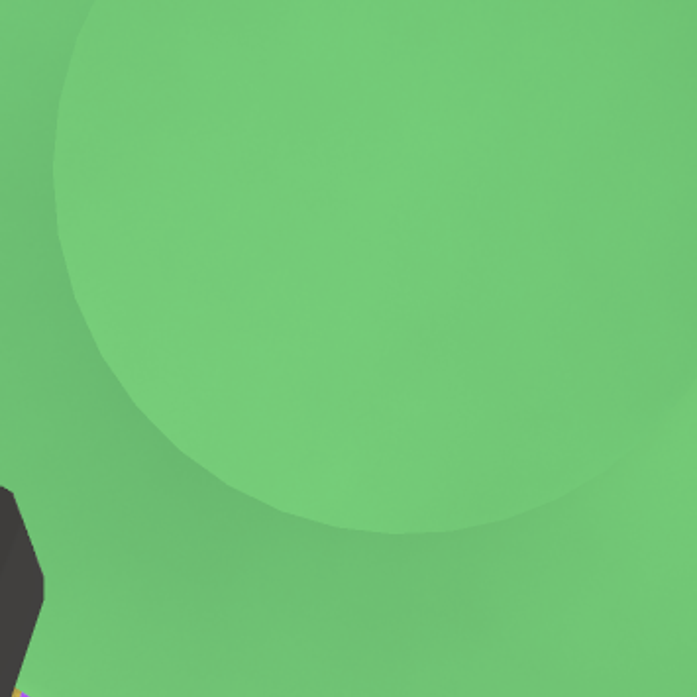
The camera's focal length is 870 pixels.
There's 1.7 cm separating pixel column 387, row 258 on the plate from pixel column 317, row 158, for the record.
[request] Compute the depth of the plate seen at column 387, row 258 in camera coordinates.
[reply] 12.4 cm
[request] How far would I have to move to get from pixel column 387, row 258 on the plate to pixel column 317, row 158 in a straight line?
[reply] 1.7 cm
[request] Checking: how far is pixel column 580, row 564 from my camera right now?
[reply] 13.1 cm
